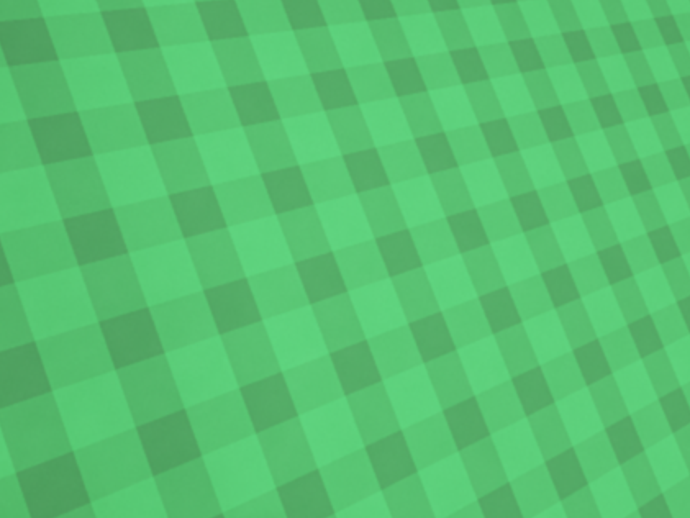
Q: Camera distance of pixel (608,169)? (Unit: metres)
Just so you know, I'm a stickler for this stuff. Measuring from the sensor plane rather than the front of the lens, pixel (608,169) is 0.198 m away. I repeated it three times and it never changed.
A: 0.198 m.
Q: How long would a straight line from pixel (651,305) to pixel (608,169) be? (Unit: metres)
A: Around 0.042 m.
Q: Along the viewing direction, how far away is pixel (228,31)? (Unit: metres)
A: Around 0.159 m.
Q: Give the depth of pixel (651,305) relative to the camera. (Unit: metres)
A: Around 0.19 m.
